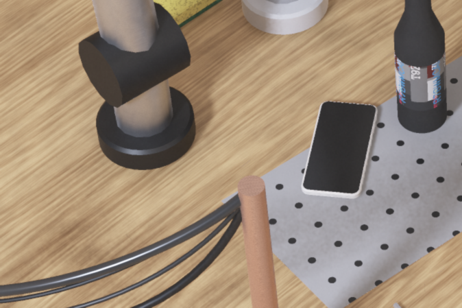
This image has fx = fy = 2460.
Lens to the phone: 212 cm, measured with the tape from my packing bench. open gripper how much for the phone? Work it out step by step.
Distance ≈ 212.0 cm, as given
Endpoints: (311, 143), (368, 155)
Span in the image = √((368 - 311)² + (155 - 143)²) = 58 px
Real span = distance · span in the image / focal length = 212.0 · 58 / 2460 = 5.0 cm
